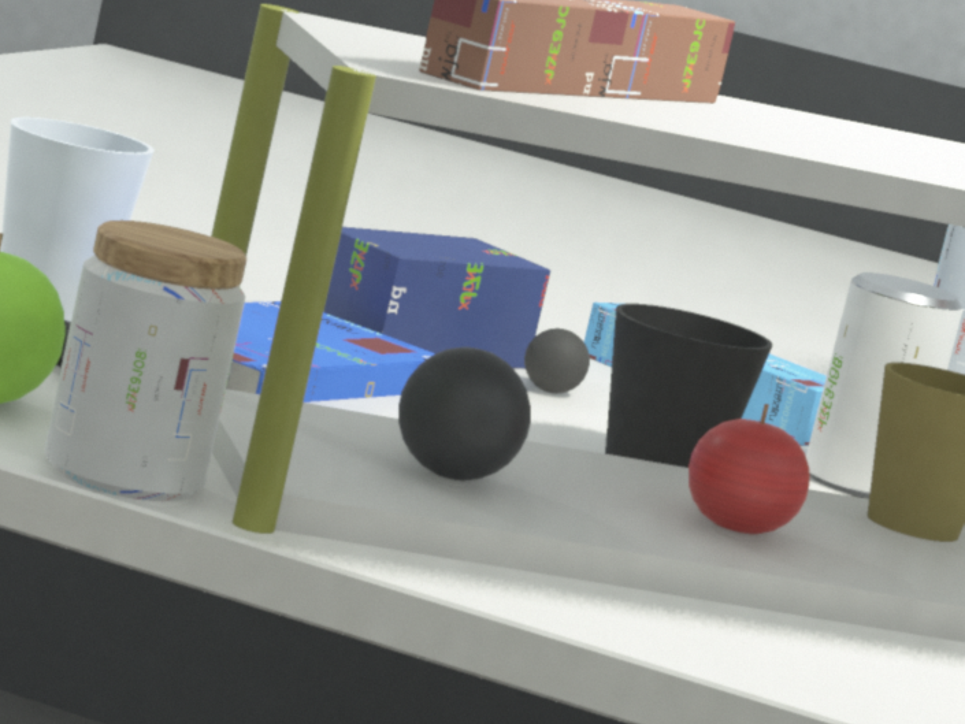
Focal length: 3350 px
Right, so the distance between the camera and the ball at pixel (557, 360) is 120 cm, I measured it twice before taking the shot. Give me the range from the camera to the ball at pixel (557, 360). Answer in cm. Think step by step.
Depth = 120.0 cm (as stated)
There's nothing to calculate: the depth is 120.0 cm.
